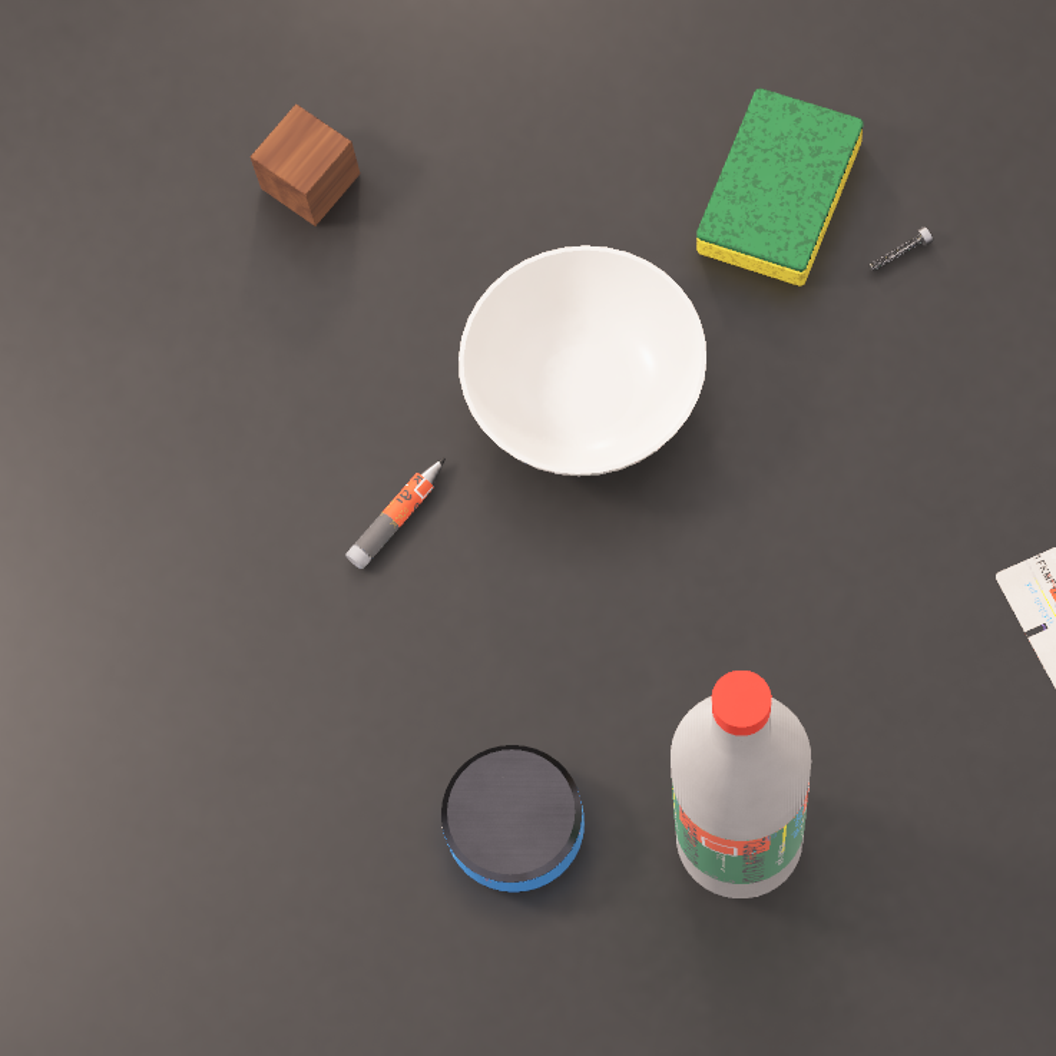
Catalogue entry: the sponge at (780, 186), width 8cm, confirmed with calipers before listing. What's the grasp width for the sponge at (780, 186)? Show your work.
True size = 8.0 cm (as stated)
So the width is 8.0 cm.
